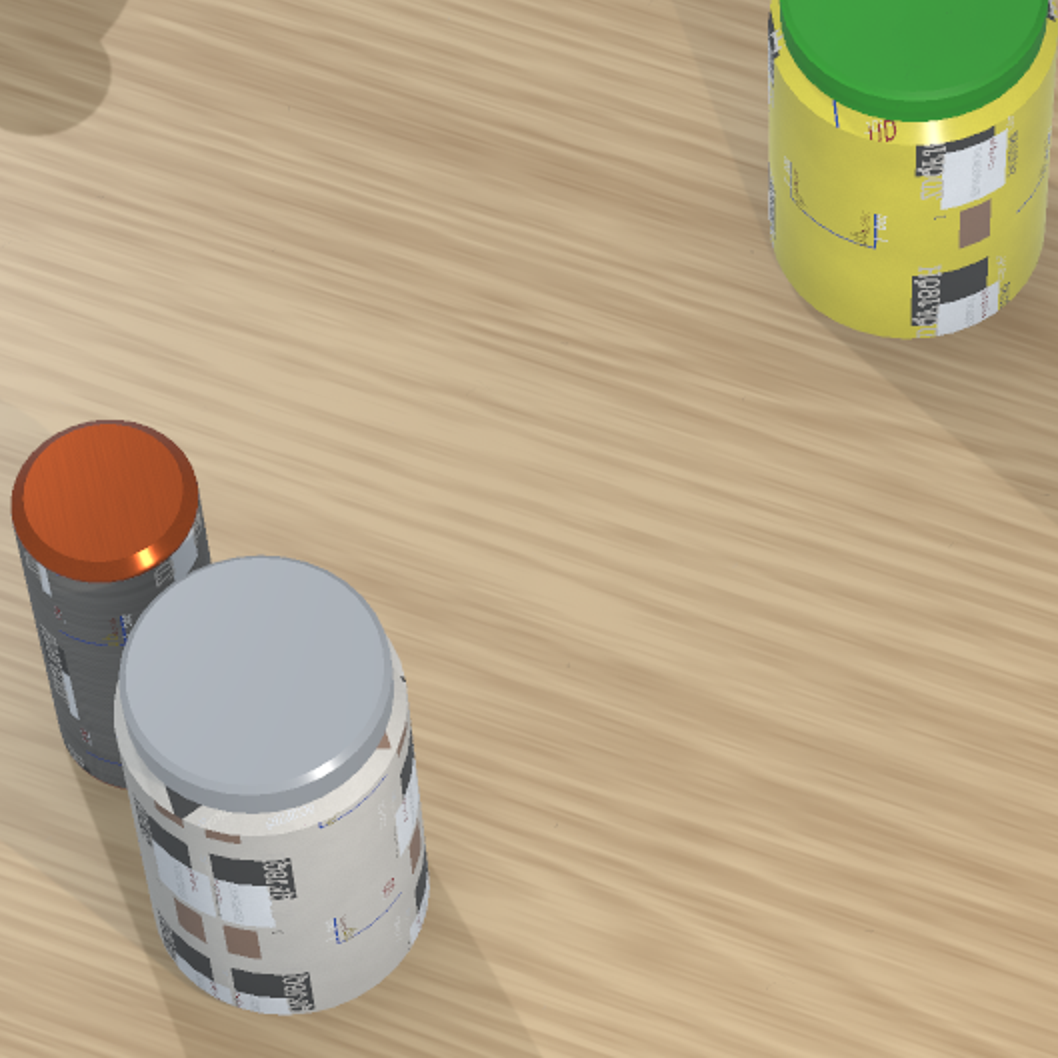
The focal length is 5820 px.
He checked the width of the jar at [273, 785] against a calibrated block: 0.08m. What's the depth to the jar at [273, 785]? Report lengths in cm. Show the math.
Actual size = 8.0 cm, as given
Endpoints: (133, 813), (414, 756)
Size in the image = √((414 − 133)² + (813 − 756)²) = 287 px
Distance = focal length × actual size / size in the image = 5820 × 8.0 / 287 = 162.2 cm
